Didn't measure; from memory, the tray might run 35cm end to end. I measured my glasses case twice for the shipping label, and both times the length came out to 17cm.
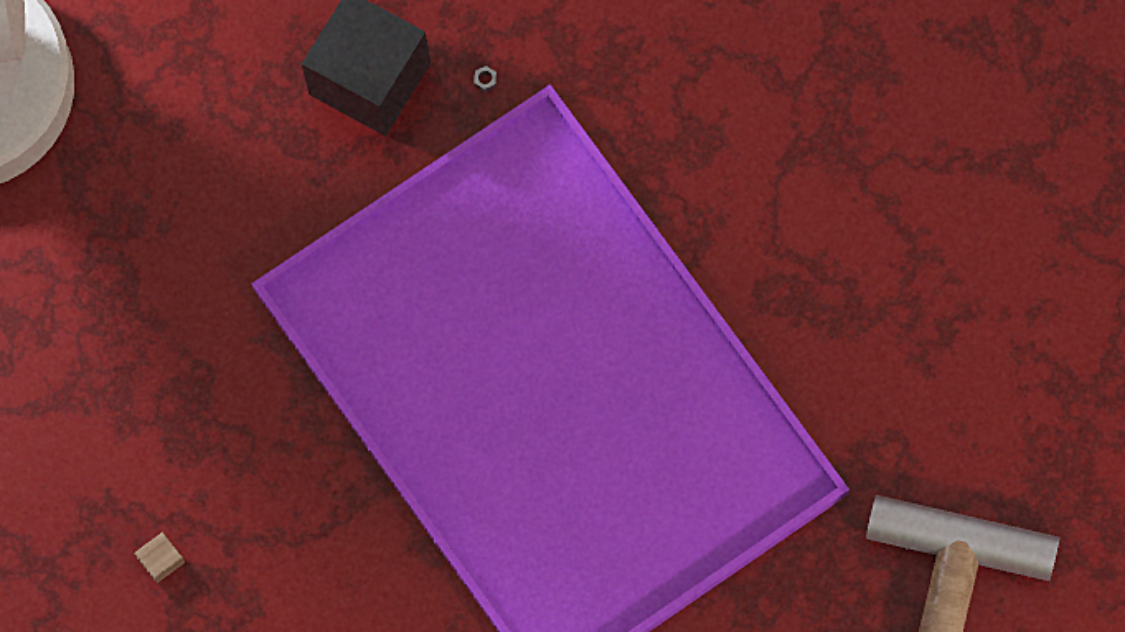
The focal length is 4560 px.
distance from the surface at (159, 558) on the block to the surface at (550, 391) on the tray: 25cm
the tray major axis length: 31cm
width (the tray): 22cm
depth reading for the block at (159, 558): 266cm
